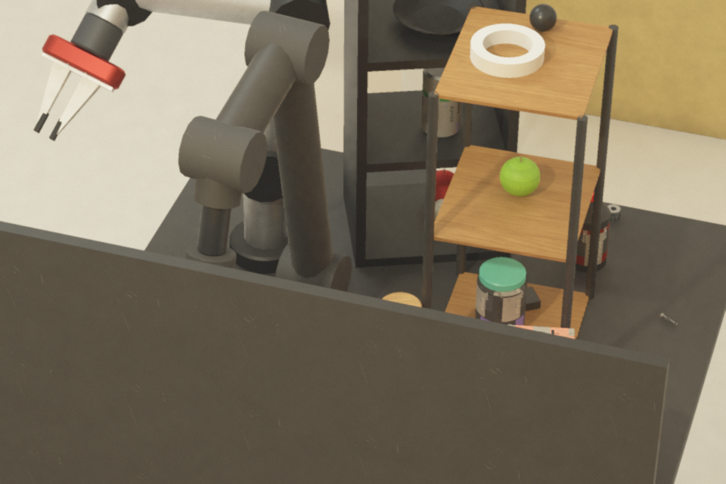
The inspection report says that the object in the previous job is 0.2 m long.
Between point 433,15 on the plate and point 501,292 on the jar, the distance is 0.5 m.
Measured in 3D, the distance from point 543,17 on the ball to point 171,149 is 2.3 m.
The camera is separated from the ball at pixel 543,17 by 3.5 m.
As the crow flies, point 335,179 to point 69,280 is 1 m.
